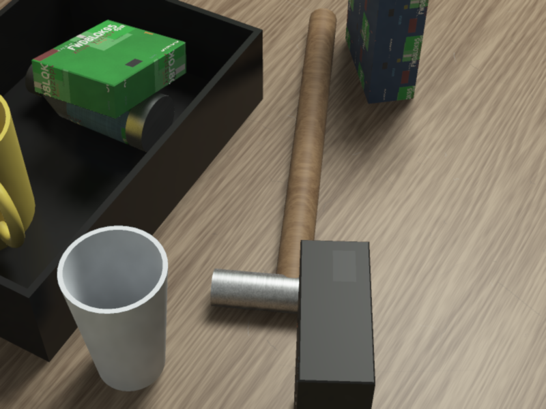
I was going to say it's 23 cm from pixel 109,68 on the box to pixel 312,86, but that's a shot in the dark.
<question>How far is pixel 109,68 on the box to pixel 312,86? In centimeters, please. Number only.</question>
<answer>17.6</answer>
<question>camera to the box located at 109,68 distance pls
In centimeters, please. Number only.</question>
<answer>71.8</answer>
